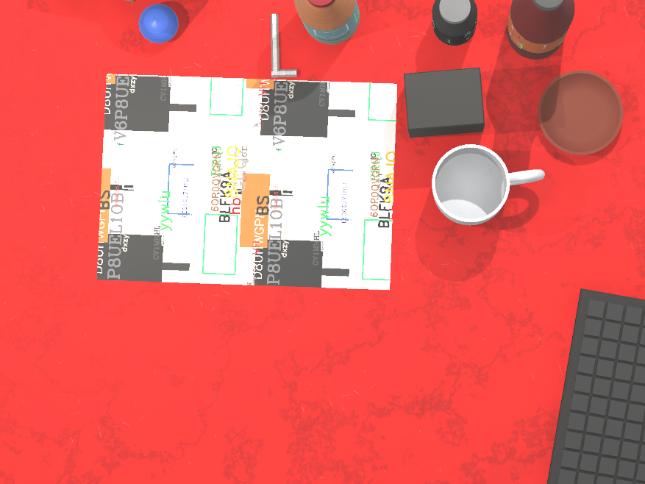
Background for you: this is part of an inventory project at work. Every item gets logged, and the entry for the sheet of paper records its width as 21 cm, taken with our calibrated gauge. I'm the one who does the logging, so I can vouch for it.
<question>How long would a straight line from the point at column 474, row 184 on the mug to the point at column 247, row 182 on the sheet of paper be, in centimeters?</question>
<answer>23</answer>
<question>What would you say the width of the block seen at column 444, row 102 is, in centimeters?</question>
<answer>8</answer>
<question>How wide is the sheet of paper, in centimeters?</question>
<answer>21</answer>
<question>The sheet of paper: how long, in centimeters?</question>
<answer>30</answer>
